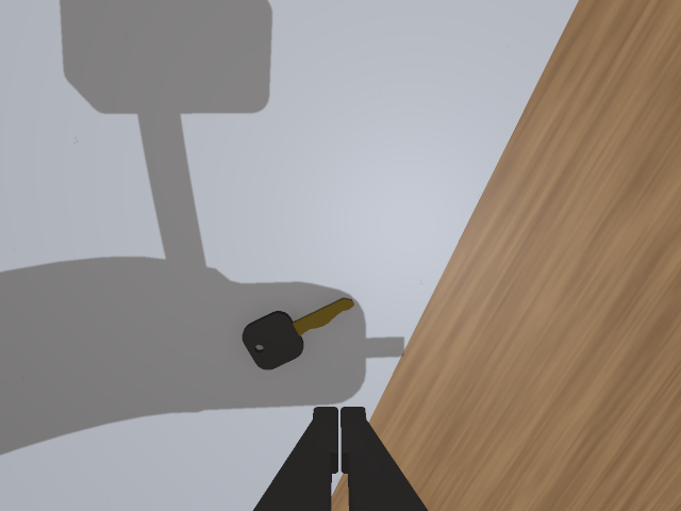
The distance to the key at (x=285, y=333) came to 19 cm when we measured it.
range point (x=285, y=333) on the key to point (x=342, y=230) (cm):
5.4
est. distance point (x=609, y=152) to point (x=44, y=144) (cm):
23.9
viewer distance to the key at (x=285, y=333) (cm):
19
